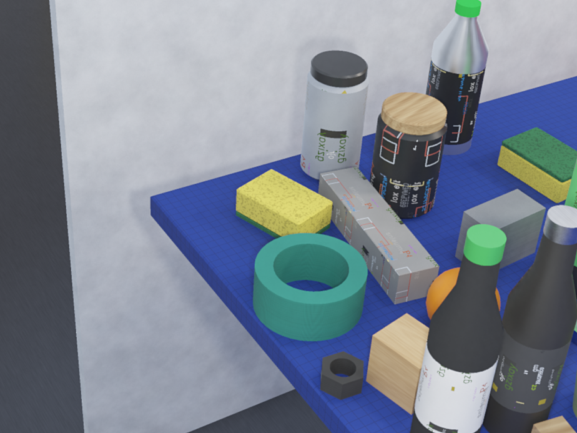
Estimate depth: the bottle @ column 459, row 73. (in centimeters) 125.7 cm
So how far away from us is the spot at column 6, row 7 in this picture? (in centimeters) 319.2 cm
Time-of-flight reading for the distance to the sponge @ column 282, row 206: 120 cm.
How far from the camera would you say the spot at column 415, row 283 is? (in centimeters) 112.5 cm
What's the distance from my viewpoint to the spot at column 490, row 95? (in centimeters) 189.8 cm
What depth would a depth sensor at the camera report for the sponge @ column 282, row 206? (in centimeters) 120 cm
